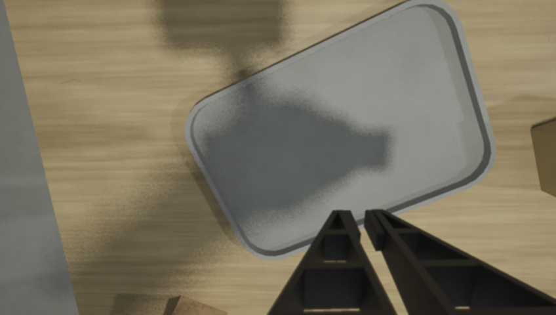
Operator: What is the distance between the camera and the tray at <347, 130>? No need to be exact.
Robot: Maybe 19 cm.
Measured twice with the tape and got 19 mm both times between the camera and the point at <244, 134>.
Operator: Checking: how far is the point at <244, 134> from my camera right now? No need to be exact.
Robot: 19 mm can't be right. It looks like about 19 cm.
